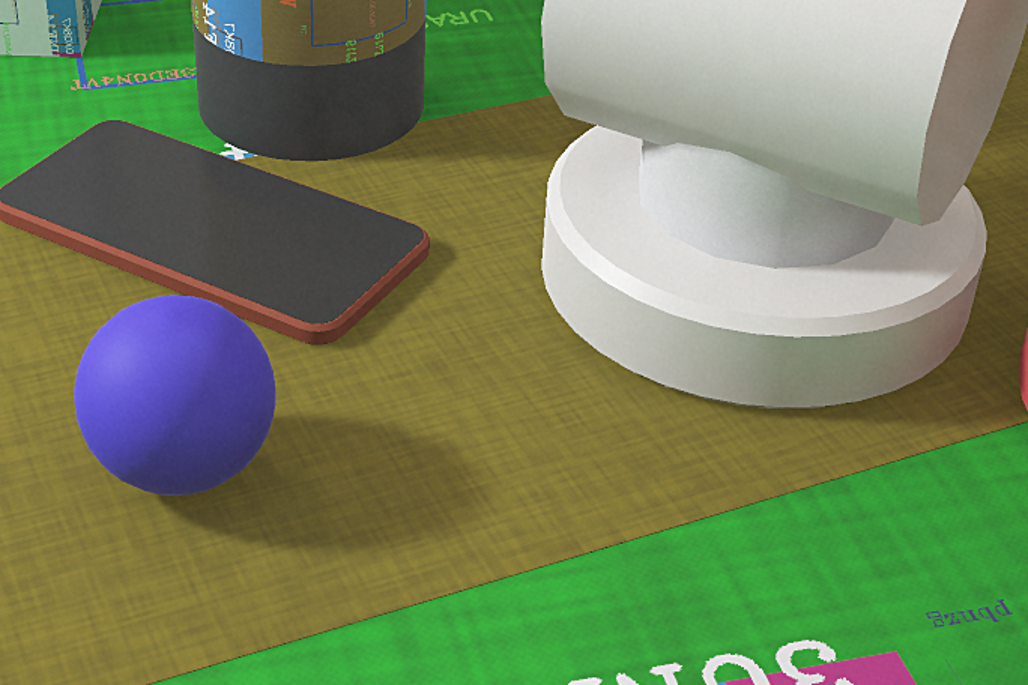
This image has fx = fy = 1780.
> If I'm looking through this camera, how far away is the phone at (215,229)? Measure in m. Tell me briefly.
I'd estimate 0.61 metres.
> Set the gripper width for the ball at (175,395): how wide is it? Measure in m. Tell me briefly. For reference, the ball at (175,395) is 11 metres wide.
That 11 metres doesn't fit this picture. I'd estimate 0.054 metres.
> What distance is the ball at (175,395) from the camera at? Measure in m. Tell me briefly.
Roughly 0.478 metres from the viewpoint.
